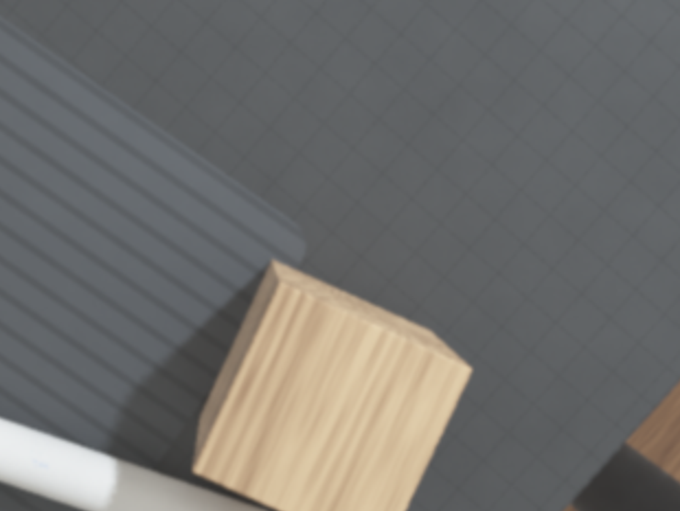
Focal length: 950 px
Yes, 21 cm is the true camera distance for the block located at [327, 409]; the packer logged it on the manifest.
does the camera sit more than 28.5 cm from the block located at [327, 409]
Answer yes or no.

no

